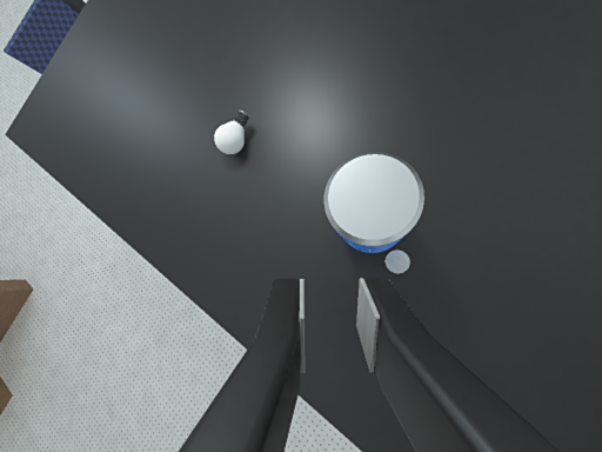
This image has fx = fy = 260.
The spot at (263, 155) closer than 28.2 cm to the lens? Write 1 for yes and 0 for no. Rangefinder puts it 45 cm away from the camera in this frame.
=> 0
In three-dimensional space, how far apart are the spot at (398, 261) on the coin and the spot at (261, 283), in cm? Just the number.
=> 21.1
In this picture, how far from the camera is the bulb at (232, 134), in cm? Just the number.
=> 42.2
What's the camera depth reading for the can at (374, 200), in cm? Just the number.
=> 24.9
